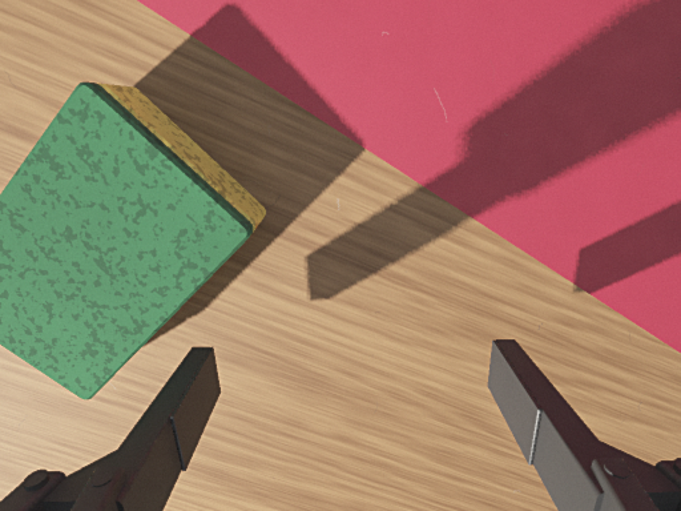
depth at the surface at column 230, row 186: 13.6 centimetres
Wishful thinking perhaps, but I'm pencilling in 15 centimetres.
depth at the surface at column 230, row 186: 13.6 centimetres
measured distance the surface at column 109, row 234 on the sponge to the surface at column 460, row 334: 14 centimetres
